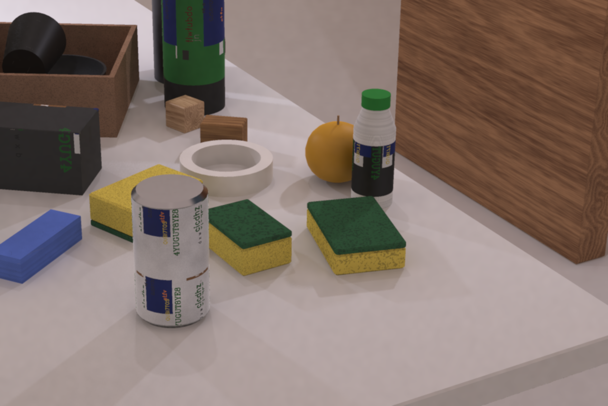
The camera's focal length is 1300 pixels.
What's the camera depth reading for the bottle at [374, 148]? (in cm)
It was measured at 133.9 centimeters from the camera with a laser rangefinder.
133.9 centimeters

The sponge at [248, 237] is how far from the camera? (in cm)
122.8 centimeters

